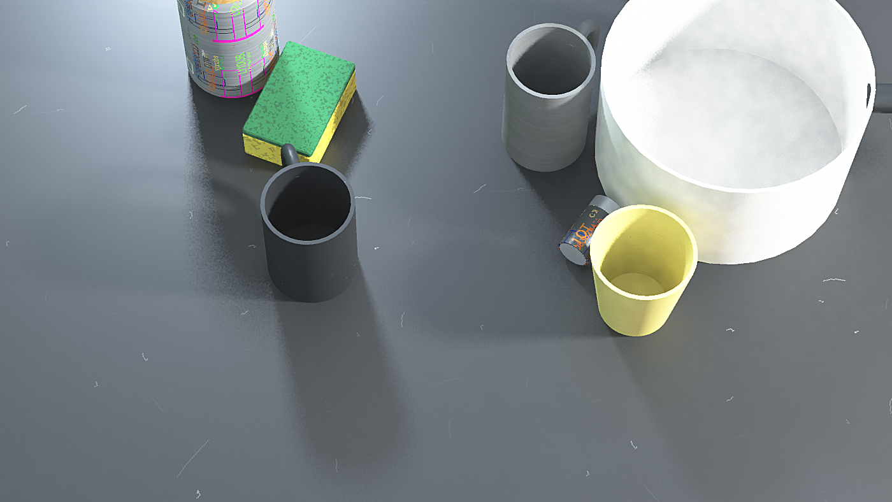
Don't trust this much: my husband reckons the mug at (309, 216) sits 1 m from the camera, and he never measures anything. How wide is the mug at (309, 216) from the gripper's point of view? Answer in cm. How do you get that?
Distance from the camera ≈ 164.0 cm
Edge pixels: (262, 224), (355, 220)
Apparent size = √((355 - 262)² + (224 - 220)²) = 93 px
Focal length ≈ 2300 px
True size = distance from the camera × apparent size / focal length = 164.0 × 93 / 2300 = 6.6 cm
